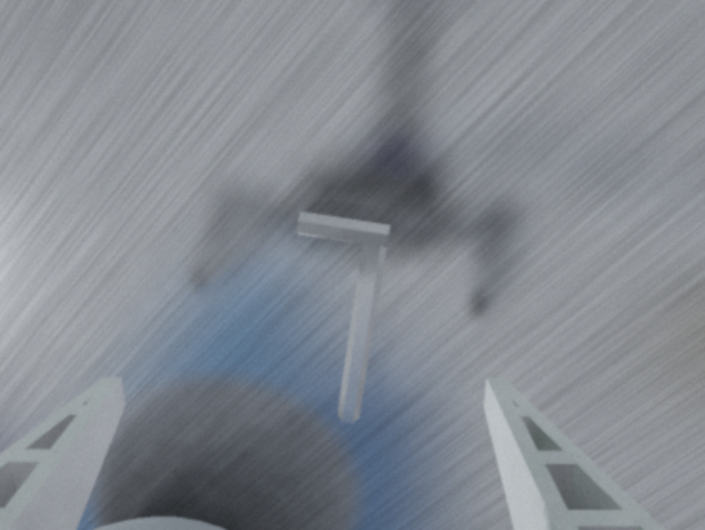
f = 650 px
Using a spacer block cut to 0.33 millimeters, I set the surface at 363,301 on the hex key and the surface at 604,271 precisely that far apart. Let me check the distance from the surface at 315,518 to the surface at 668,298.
126 millimeters
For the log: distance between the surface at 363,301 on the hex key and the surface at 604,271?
About 63 millimeters, going by the photo. Is 0.33 millimeters a typo?
